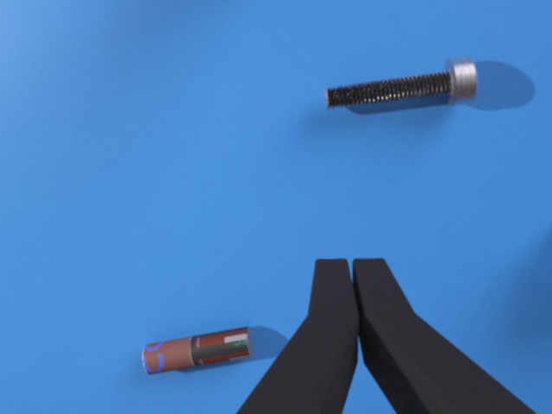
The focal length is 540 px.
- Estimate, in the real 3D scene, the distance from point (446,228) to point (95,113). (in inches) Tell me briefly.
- 6 inches or so.
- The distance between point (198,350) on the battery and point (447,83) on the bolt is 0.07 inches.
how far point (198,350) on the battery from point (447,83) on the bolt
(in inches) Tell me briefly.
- About 6 inches, going by the photo. Is 0.07 inches a typo?
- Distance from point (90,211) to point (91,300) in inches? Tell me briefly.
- roughly 2 inches
